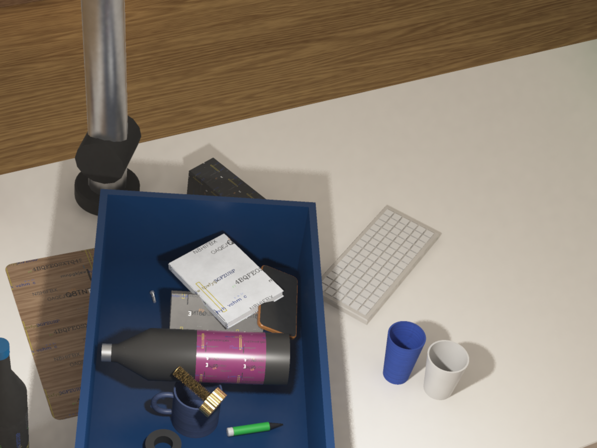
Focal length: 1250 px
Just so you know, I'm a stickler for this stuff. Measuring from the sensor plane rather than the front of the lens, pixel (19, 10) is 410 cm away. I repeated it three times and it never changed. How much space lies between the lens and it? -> 410 cm
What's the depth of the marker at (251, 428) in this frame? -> 212 cm
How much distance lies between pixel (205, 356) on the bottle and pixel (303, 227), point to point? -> 41 cm
